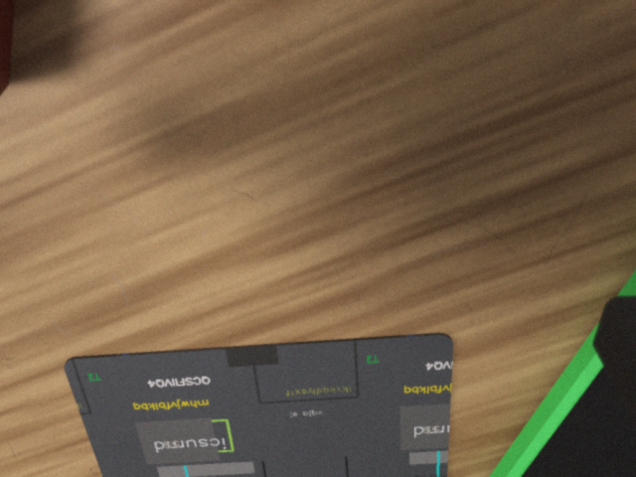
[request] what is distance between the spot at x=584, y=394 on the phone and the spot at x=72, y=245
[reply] The distance from the spot at x=584, y=394 on the phone to the spot at x=72, y=245 is 0.111 m.
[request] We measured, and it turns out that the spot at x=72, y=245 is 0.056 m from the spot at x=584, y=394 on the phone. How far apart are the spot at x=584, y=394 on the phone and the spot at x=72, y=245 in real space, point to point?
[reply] The straight-line distance between the spot at x=584, y=394 on the phone and the spot at x=72, y=245 is 0.056 m.
